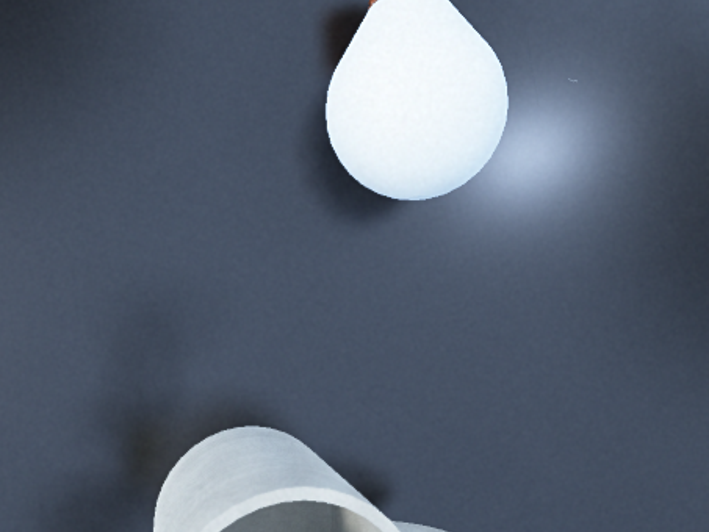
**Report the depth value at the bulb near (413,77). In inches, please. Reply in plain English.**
Looks like 7 inches.

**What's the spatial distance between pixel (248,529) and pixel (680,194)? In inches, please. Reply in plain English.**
Approximately 8.9 inches.

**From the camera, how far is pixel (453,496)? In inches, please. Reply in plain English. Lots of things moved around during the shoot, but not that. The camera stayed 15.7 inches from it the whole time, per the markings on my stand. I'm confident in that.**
I'll go with the given 15.7 inches.

